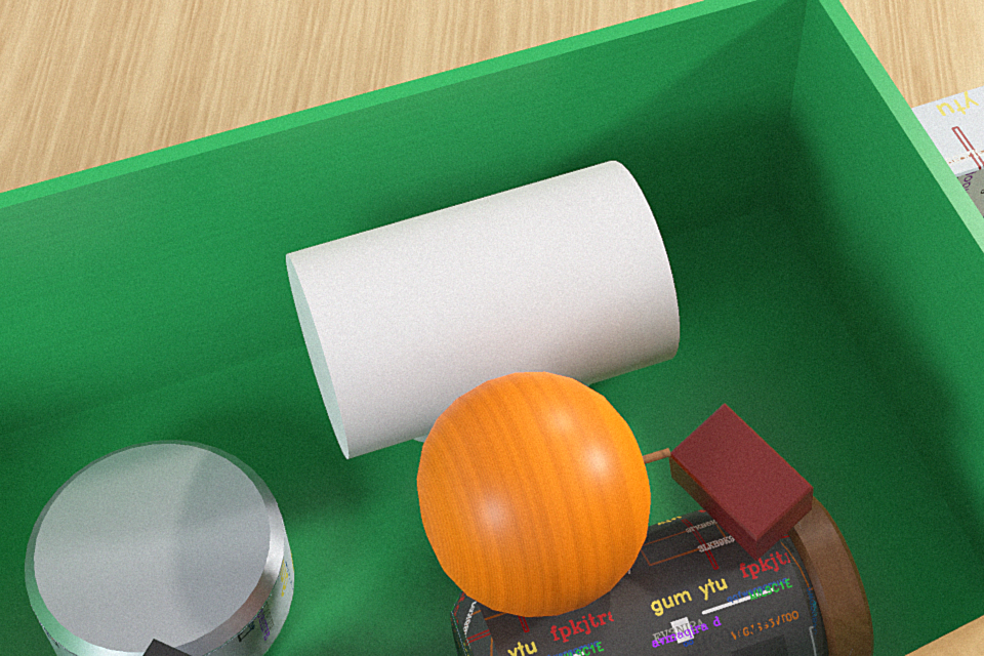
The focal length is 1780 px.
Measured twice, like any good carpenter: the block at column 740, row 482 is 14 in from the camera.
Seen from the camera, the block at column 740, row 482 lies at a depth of 14 in.
